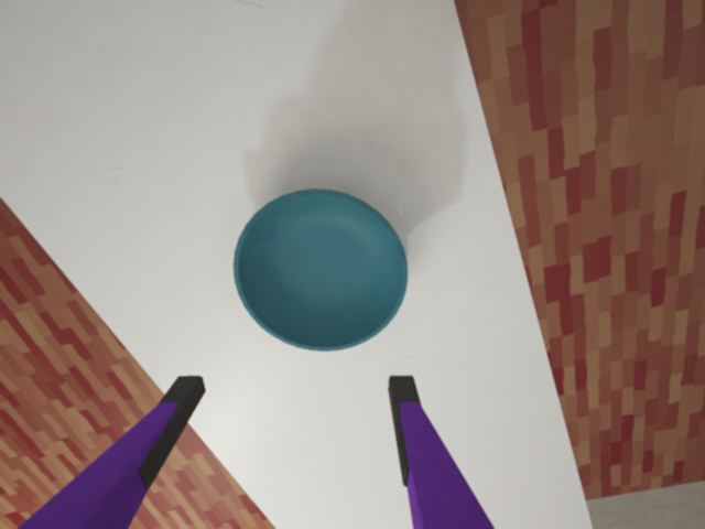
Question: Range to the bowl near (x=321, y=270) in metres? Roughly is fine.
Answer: 0.19

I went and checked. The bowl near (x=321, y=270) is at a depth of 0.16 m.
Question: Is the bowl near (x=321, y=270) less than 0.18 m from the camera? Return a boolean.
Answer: true

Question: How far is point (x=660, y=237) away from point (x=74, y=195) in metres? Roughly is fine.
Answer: 0.31

